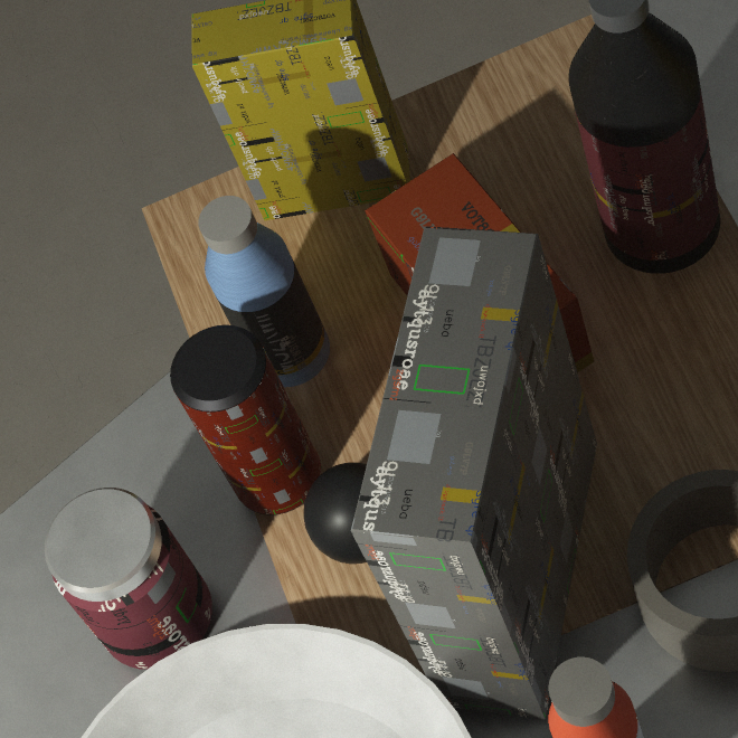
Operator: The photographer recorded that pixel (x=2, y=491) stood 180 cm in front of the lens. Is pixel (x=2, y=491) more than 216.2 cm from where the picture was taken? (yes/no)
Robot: No.
